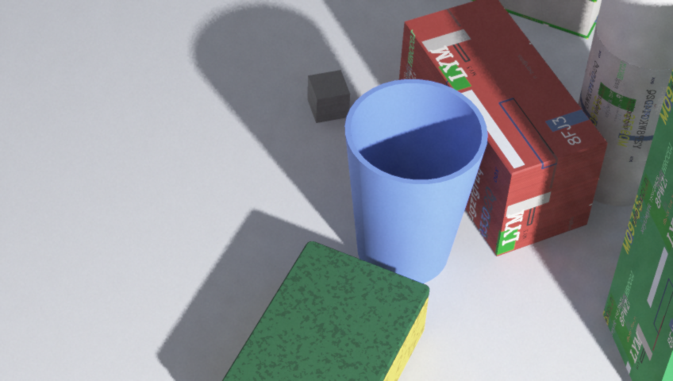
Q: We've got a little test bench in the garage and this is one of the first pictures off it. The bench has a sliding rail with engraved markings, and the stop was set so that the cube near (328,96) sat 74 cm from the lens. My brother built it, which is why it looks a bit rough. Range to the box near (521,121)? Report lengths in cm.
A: About 67.7 cm.
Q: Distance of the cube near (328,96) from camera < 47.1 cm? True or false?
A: False.
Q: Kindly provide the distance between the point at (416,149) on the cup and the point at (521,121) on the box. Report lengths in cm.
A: About 4.8 cm.
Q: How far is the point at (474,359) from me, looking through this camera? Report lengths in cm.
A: About 66.4 cm.
